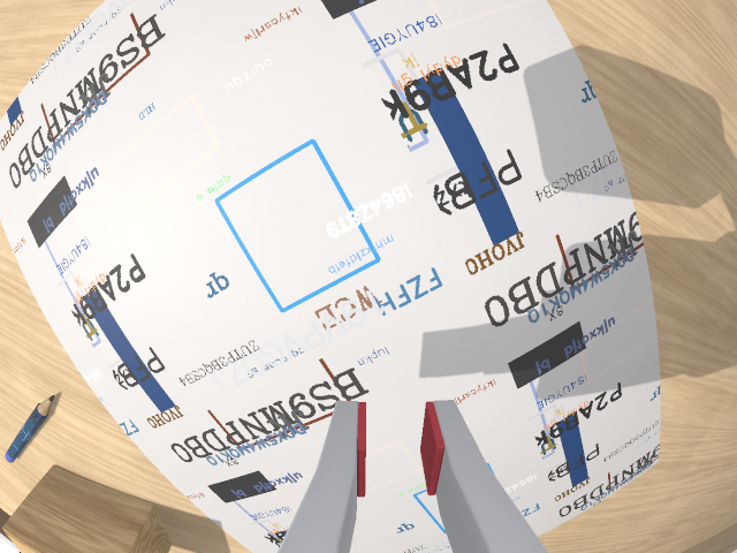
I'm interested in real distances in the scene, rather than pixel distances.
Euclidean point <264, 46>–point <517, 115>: 0.073 meters.
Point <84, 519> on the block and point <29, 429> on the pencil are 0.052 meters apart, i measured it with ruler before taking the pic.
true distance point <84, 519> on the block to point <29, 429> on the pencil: 0.052 meters.
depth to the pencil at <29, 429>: 0.108 meters.
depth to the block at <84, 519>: 0.101 meters.
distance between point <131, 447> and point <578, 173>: 0.195 meters.
